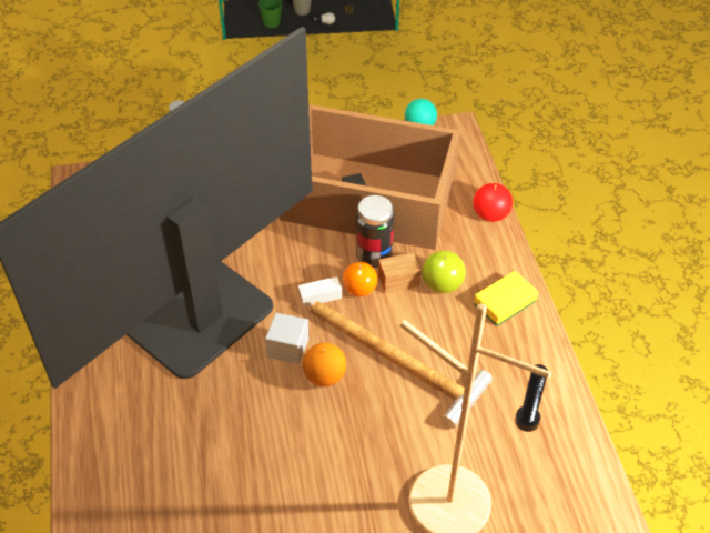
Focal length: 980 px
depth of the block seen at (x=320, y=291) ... 67.4 inches
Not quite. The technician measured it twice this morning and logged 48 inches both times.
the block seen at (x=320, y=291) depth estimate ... 48 inches
